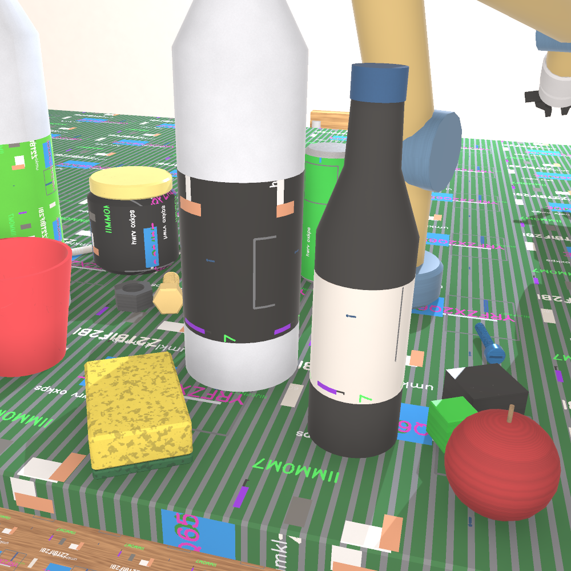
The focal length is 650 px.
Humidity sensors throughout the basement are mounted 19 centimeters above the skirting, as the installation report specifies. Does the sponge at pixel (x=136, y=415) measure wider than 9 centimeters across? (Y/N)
N
